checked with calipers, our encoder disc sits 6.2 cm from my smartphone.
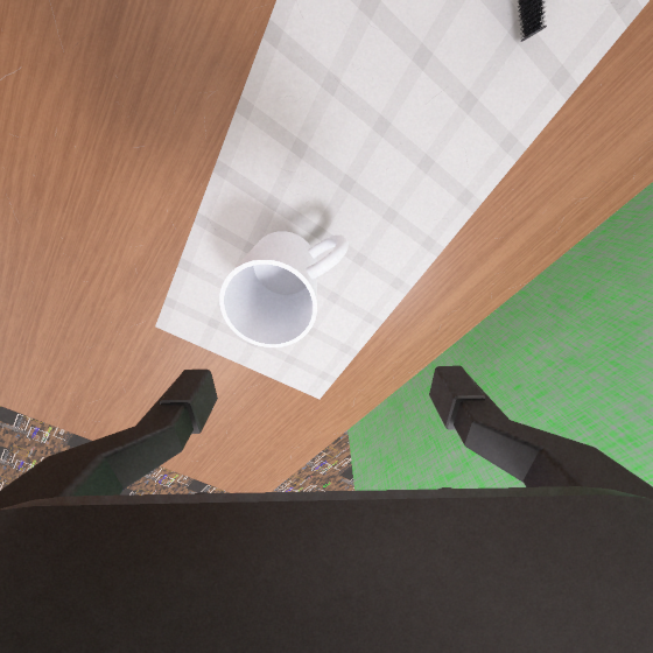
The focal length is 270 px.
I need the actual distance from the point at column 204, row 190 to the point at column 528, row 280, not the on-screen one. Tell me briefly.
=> Estimated: 35.9 cm.
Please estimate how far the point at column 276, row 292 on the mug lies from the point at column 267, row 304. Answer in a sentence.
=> It comes to 3.5 cm.
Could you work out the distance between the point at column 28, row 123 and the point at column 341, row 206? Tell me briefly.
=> Roughly 27.2 cm.
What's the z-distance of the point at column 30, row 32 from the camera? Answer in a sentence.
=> The camera is 19.8 cm from the point at column 30, row 32.
